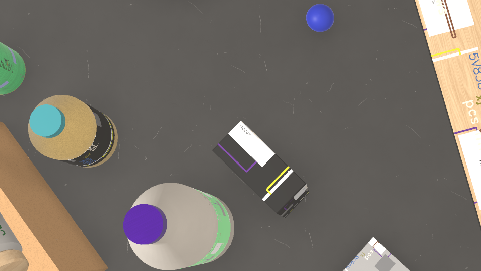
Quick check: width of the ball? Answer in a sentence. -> My estimate is 3 centimetres.
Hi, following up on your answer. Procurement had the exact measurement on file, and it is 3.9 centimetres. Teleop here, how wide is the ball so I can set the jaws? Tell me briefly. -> 3.9 centimetres wide.
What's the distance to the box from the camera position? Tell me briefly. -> Depth: 102 centimetres.
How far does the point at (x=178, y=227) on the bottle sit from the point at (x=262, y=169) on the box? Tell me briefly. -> Straight line: 13.5 centimetres.
